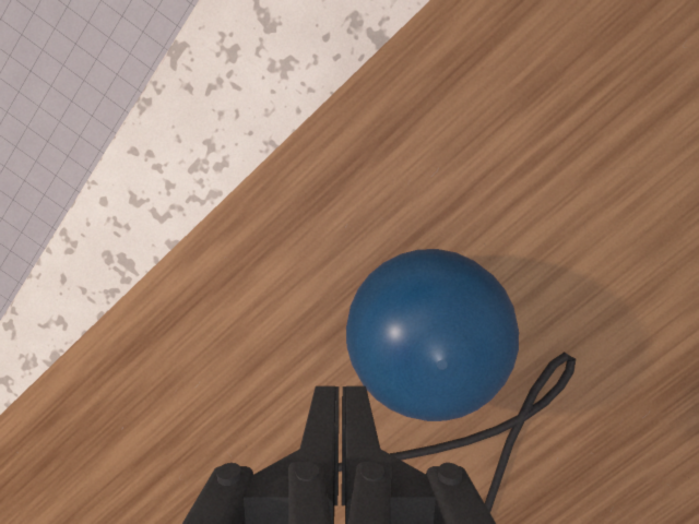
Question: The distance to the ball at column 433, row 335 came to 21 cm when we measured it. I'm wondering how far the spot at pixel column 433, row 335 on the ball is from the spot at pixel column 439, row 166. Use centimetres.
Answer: 11.7cm

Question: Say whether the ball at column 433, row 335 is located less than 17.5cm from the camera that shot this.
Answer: No

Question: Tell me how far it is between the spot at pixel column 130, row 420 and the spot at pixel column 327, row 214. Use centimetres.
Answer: 19.4cm

